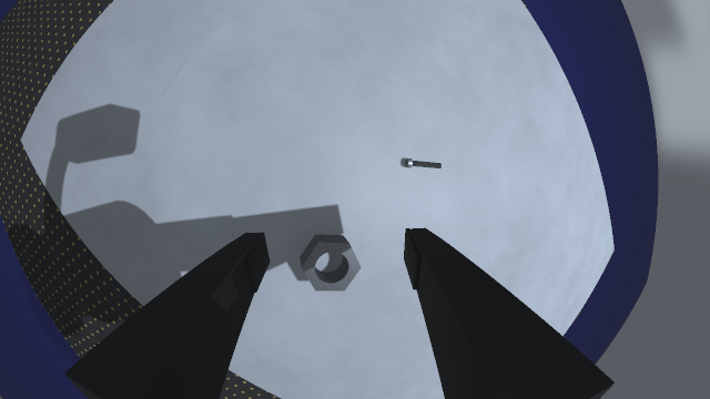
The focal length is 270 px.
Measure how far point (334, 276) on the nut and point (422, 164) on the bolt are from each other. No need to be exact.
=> 9 centimetres.
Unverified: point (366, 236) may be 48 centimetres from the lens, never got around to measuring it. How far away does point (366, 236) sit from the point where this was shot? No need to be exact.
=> 18 centimetres.
